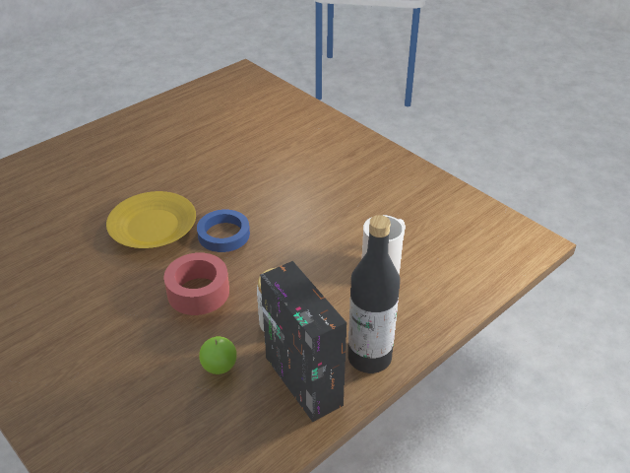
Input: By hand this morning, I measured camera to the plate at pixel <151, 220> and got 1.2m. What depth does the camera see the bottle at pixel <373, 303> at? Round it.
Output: 0.87m
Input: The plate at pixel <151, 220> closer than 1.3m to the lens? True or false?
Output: True
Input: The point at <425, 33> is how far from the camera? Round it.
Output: 2.83m
